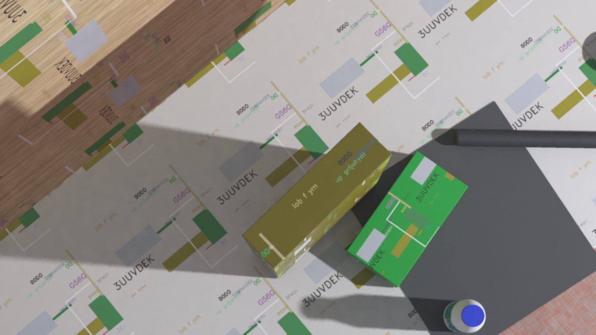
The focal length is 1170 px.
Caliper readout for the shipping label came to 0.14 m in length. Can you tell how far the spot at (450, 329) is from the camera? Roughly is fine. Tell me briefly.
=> Approximately 1.7 m.
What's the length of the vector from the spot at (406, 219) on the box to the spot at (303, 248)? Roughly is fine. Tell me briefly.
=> approx 0.2 m
